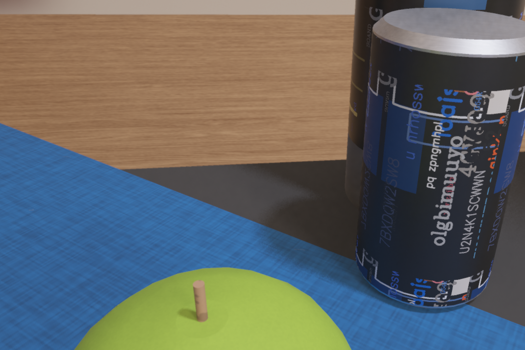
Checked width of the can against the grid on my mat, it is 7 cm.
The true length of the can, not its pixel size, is 15 cm.
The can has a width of 7 cm.
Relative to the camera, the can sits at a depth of 21 cm.
